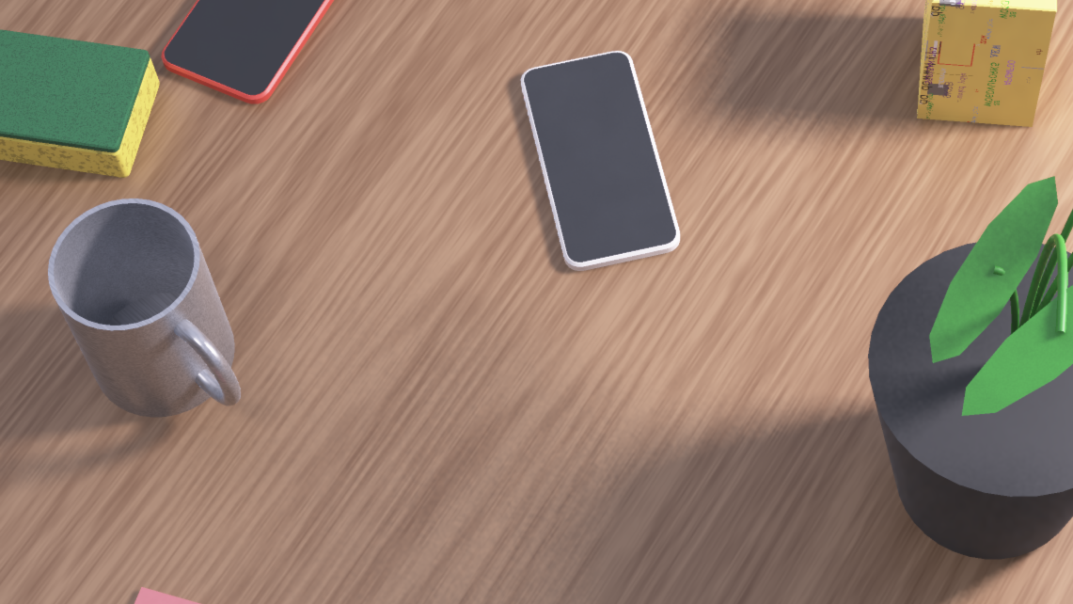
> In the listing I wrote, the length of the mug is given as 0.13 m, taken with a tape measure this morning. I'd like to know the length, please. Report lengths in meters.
0.13 m end to end.
